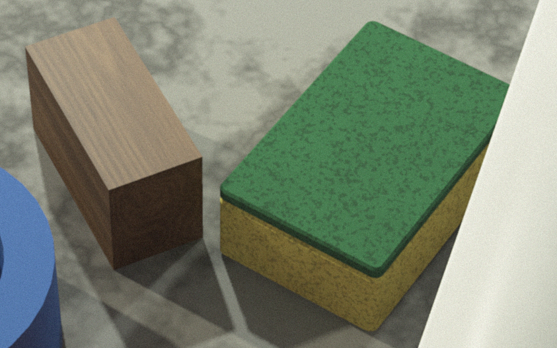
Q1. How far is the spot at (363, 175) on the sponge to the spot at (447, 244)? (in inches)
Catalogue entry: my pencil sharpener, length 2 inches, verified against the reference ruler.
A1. Roughly 2 inches

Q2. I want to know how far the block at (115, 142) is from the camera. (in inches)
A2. Roughly 29.5 inches

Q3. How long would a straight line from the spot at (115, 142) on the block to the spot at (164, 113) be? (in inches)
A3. Roughly 0.9 inches

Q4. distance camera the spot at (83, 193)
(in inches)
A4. Roughly 30.4 inches

